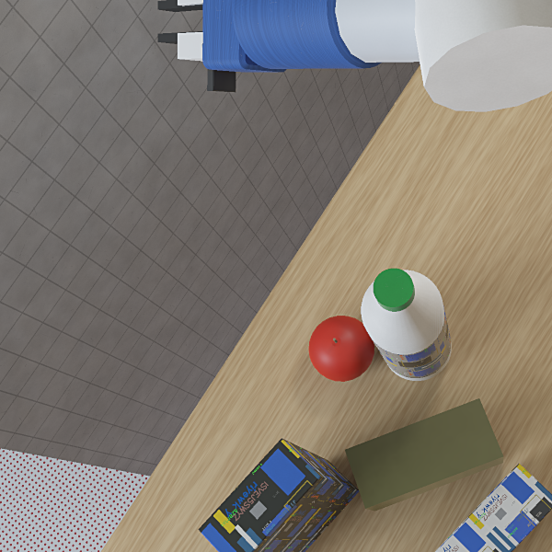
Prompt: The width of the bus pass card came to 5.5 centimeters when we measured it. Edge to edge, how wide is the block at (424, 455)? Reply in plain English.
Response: 5.6 centimeters, roughly.

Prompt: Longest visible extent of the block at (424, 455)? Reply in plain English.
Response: My estimate is 12.4 centimeters.

